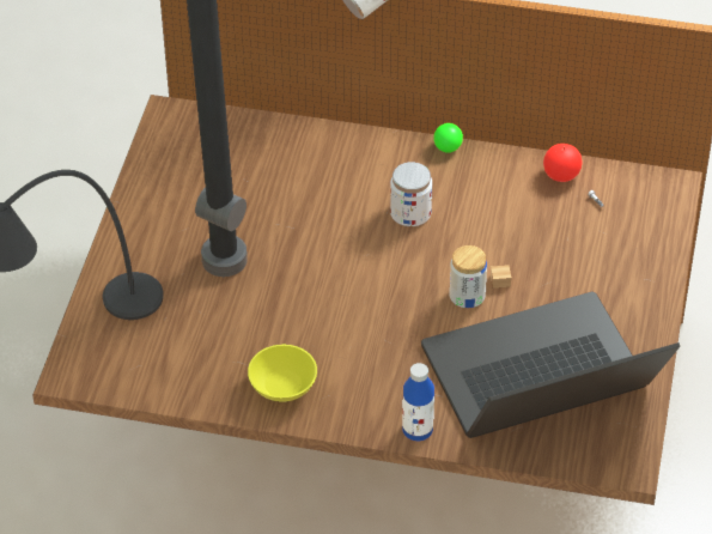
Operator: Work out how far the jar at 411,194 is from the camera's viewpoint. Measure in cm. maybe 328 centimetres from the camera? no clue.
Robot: The jar at 411,194 sits about 416 centimetres away.
